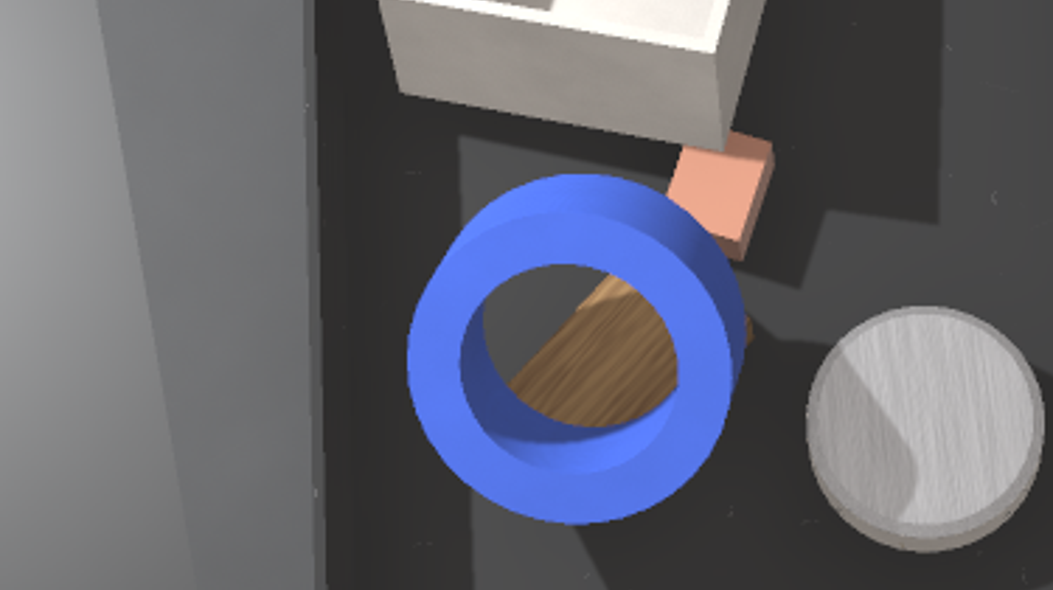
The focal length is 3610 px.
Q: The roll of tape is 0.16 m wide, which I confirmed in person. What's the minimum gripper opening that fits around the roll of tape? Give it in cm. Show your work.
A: Real size ≈ 16.0 cm (given)
No estimate is needed, so the answer is 16.0 cm.
